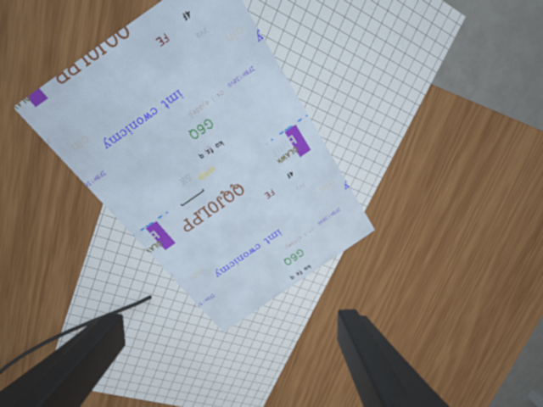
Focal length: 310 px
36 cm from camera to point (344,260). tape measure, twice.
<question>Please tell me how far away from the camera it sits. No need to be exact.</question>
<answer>36 cm</answer>
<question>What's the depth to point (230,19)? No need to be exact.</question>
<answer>about 27 cm</answer>
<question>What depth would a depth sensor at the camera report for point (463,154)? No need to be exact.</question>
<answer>about 35 cm</answer>
